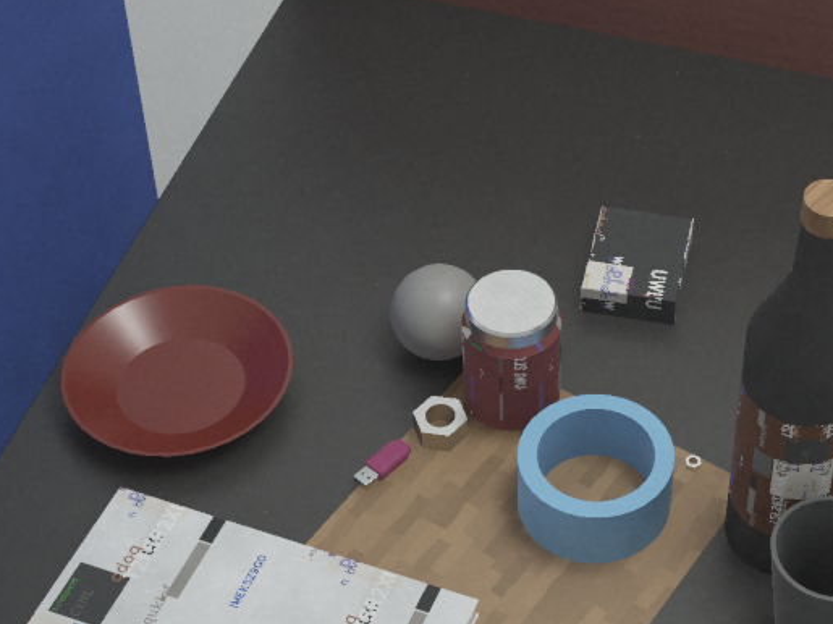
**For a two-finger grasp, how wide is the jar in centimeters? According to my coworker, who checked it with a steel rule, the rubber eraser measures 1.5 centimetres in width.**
6.3 cm wide.

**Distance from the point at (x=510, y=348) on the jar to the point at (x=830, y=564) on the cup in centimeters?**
Estimated: 24.7 cm.

